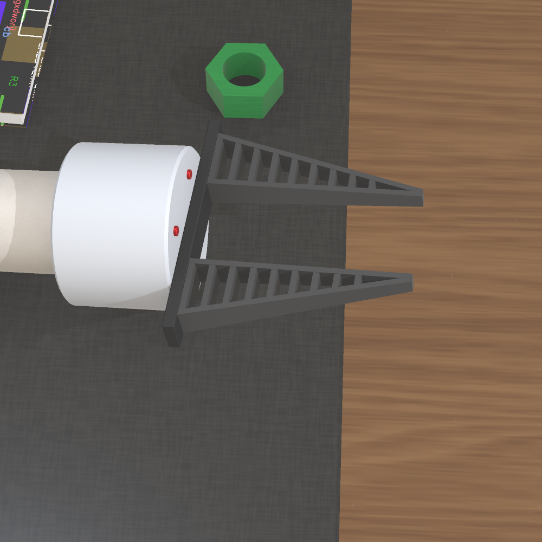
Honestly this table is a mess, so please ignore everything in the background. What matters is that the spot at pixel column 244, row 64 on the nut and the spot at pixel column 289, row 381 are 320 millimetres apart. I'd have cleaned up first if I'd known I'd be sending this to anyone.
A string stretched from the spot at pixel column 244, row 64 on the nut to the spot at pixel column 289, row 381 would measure 320 millimetres.
